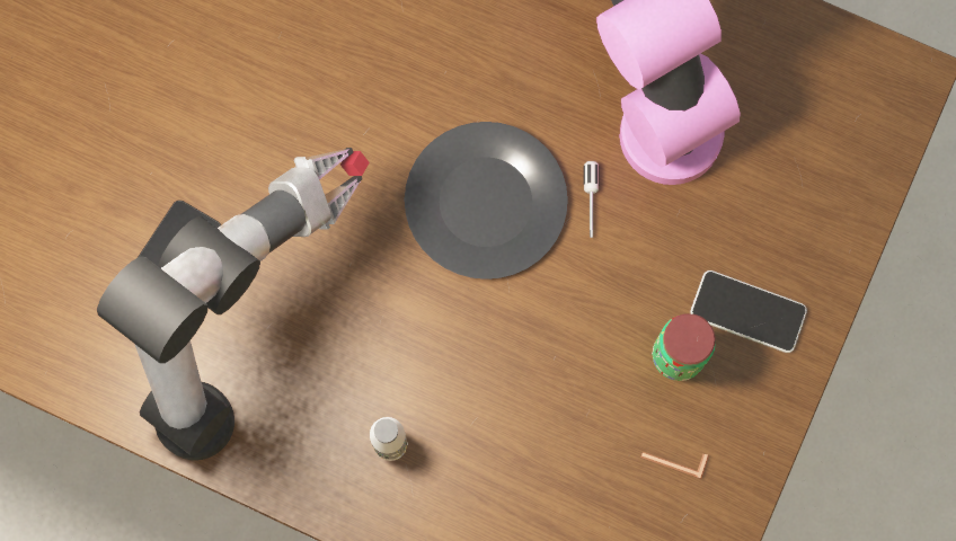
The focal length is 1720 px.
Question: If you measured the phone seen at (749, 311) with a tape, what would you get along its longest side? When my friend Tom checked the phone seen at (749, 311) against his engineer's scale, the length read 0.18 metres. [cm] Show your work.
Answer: Physical size = 18.0 cm, as given
So the length is 18.0 cm.
